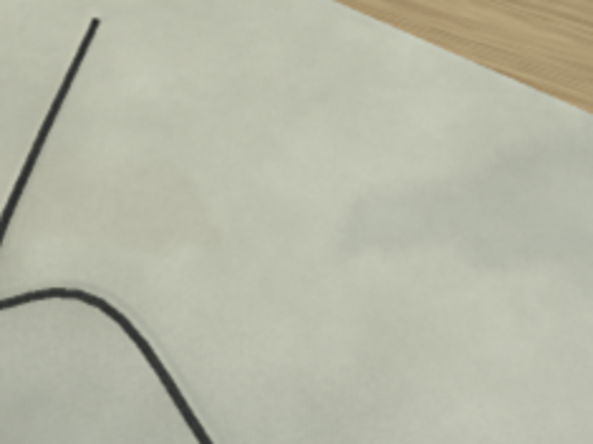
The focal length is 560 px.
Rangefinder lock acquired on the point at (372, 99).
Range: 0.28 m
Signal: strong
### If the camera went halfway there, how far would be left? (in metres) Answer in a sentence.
That would be 0.14 m.

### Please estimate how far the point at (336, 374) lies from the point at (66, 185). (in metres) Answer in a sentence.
A string stretched from the point at (336, 374) to the point at (66, 185) would measure 0.143 m.

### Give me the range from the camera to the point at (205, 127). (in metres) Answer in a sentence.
The camera is separated from the point at (205, 127) by 0.268 m.

